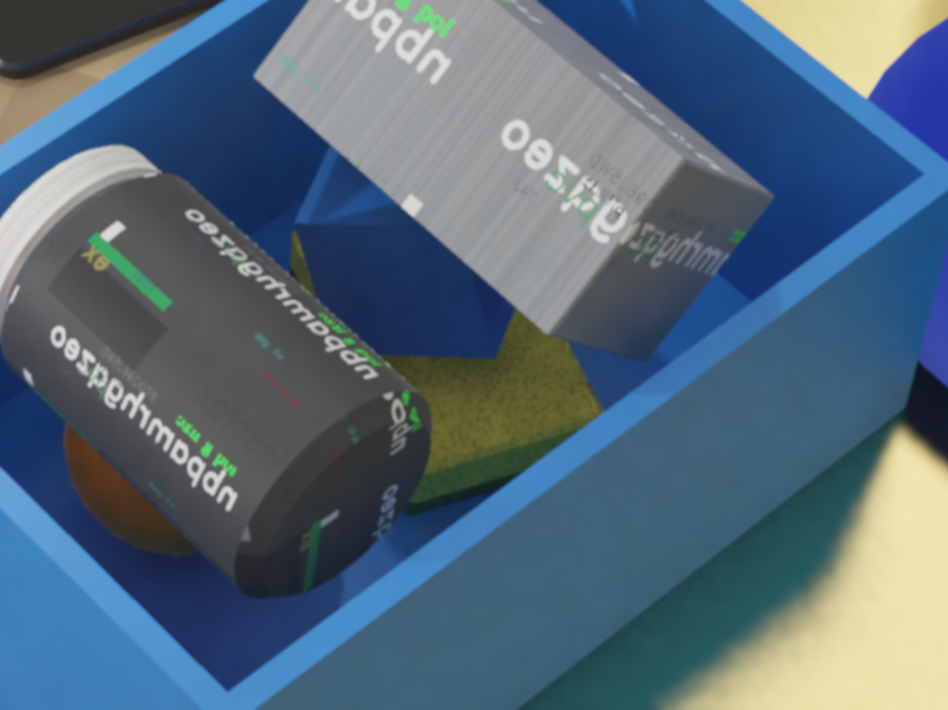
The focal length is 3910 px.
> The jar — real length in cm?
approximately 14.4 cm
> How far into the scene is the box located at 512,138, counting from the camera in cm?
approximately 114.9 cm
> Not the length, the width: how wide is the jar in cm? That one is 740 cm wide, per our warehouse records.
It looks closer to 7.5 cm, so I'd double-check that 740 cm.
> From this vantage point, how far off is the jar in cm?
approximately 110.6 cm
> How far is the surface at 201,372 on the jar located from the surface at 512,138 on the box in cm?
approximately 12.1 cm
